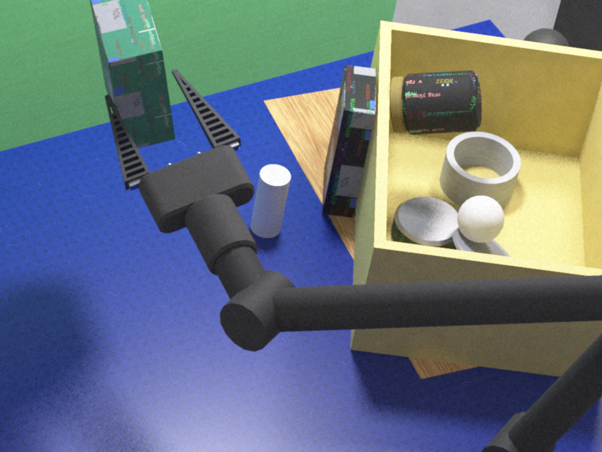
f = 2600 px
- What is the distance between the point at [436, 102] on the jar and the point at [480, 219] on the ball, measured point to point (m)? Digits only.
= 0.15
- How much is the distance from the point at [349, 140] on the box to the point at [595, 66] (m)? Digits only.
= 0.34
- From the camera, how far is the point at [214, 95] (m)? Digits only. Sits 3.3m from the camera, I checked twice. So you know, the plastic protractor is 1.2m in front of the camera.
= 3.3
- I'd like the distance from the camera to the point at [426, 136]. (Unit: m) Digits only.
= 3.3
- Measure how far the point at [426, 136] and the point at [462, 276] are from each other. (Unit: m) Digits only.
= 0.41
